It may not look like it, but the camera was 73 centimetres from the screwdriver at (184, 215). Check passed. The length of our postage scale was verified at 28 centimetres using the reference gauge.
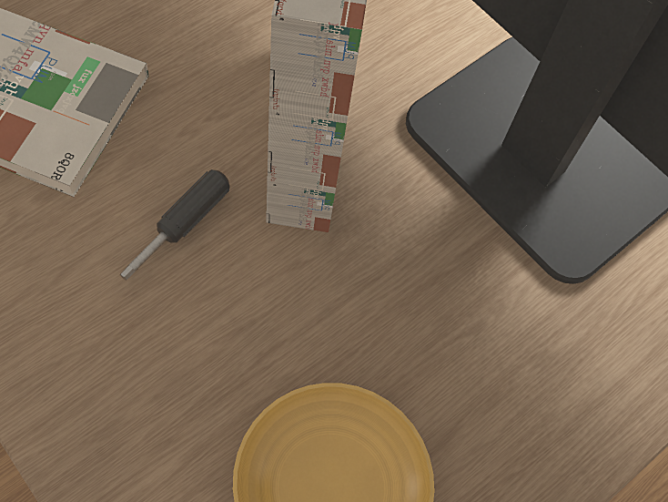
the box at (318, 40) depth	53 centimetres
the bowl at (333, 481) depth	67 centimetres
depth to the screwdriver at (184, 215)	73 centimetres
